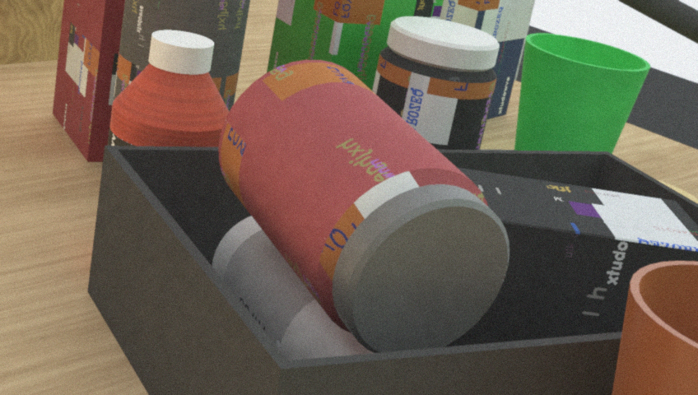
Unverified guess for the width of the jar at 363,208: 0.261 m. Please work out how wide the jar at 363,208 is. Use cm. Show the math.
Depth ≈ 45.4 cm
Edge pixels: (287, 262), (435, 149)
Apparent size = √((435 − 287)² + (262 − 149)²) = 186 px
Focal length ≈ 1180 px
Physical size = depth × apparent size ÷ focal length = 45.4 × 186 ÷ 1180 = 7.2 cm
